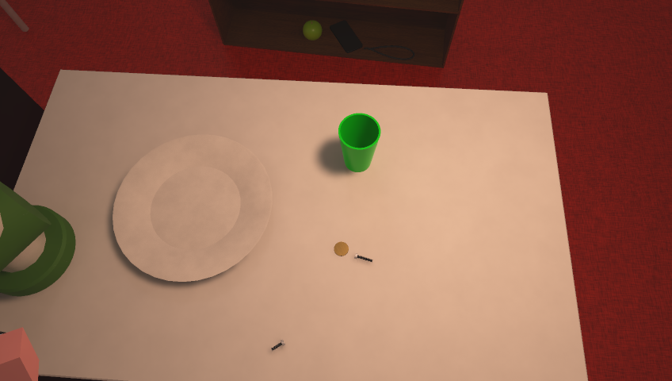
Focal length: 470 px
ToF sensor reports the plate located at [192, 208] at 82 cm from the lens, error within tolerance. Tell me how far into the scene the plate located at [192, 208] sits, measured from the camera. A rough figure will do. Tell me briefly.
Using the given value, 82 cm.
